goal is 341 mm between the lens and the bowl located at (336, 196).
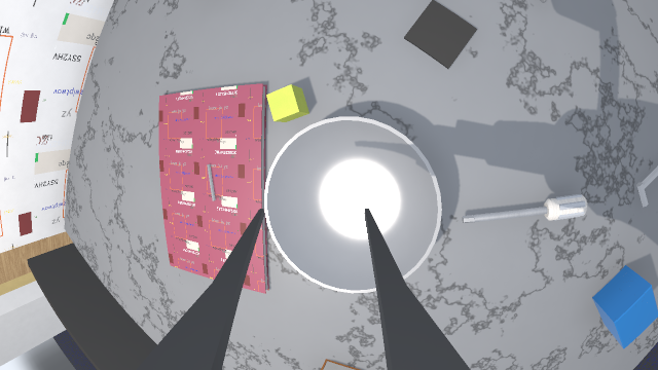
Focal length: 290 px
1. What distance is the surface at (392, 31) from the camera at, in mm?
Around 235 mm
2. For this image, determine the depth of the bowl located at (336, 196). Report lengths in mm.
Around 271 mm
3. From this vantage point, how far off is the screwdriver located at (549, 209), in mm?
Around 204 mm
